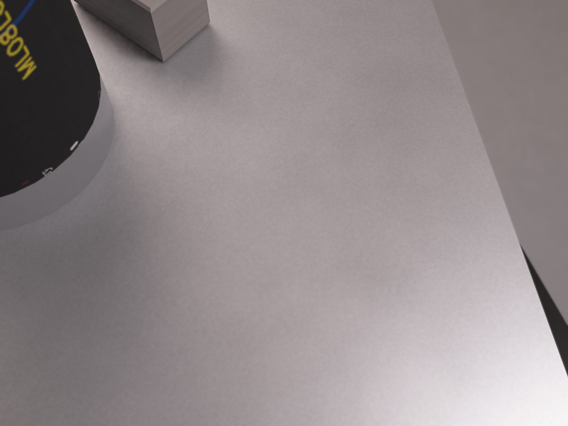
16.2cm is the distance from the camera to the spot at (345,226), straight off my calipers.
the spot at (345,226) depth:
16.2cm
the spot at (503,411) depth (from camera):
14cm
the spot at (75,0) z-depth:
19.9cm
